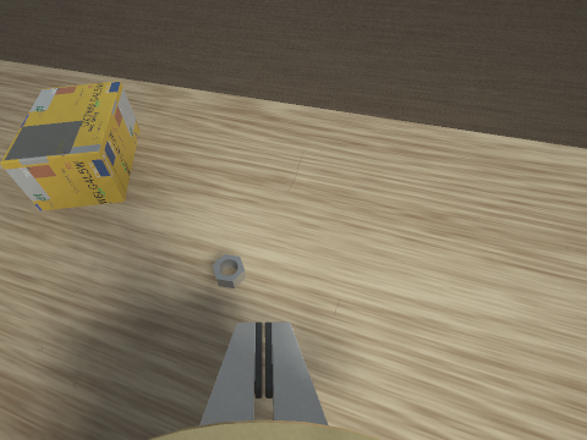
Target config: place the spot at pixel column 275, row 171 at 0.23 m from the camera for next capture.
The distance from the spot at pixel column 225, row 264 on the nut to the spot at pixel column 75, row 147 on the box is 0.115 m.
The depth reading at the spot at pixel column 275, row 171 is 0.248 m.
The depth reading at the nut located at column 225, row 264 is 0.194 m.
